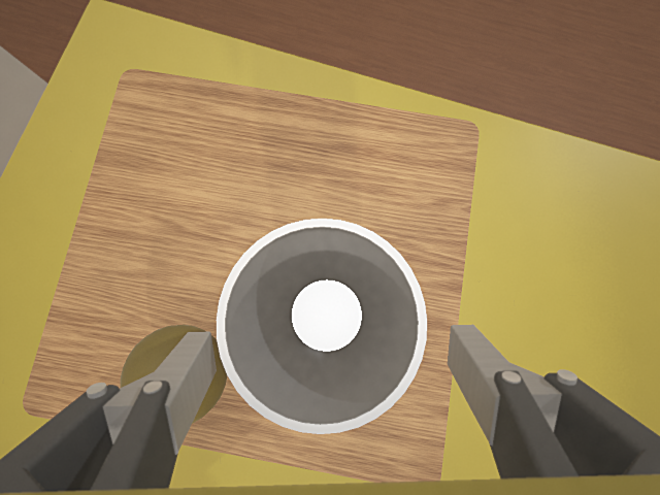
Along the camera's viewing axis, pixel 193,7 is 1368mm out.
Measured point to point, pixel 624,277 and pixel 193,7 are 1641mm apart.
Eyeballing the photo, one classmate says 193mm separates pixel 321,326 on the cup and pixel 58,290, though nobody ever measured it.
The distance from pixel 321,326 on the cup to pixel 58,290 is 182mm.
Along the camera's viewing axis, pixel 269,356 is 162mm out.
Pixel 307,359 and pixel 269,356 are 44mm apart.
